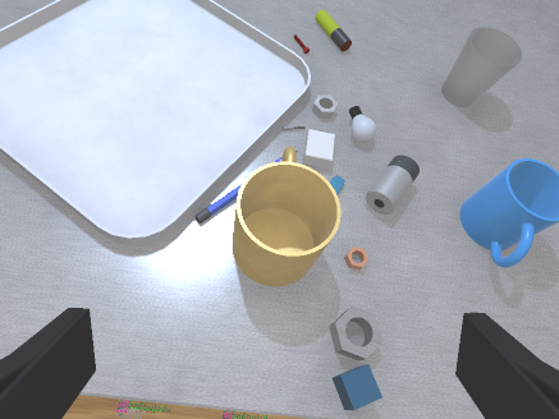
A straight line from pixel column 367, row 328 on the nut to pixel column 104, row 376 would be 8.8 in long.
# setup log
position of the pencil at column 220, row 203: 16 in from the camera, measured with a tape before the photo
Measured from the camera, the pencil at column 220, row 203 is 16 in away.
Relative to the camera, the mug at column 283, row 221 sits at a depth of 16.3 in.
